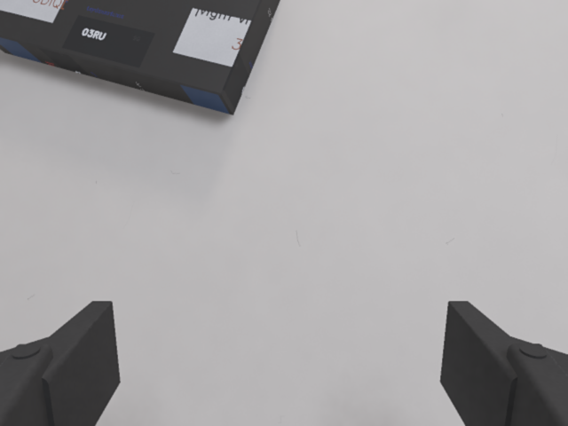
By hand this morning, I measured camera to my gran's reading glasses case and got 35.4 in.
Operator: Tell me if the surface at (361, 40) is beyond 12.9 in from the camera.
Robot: no
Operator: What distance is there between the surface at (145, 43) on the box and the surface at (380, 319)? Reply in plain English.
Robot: Looks like 7 in.
